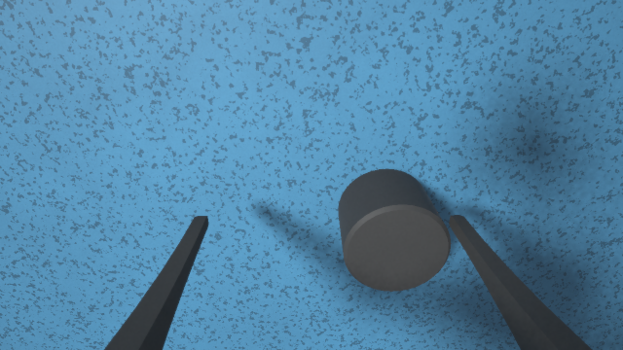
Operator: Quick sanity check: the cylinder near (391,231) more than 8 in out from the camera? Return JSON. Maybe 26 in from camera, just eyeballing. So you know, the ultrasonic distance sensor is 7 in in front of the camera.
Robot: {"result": false}
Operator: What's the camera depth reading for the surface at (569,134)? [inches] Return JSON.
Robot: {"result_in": 6.1}
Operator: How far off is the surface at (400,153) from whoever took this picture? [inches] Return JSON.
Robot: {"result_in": 6.2}
